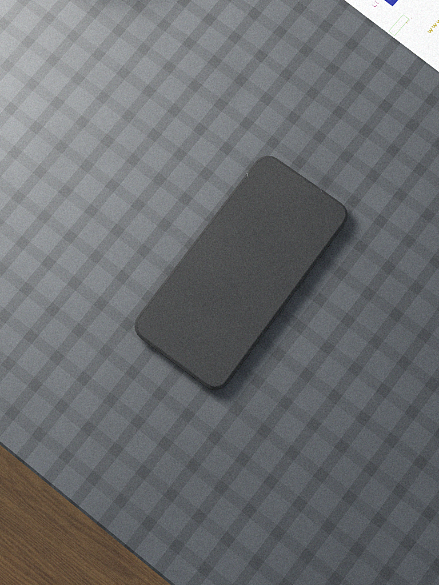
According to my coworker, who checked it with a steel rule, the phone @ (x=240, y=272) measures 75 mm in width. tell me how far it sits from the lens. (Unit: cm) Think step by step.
Real size = 7.5 cm, as given
Endpoints: (197, 238), (286, 304)
Size in pixels = sqrt((286 - 197)^2 + (304 - 238)^2) = 111 px
Focal length: about 870 px
Distance = focal length * real size / size in pixels = 870 * 7.5 / 111 = 58.8 cm
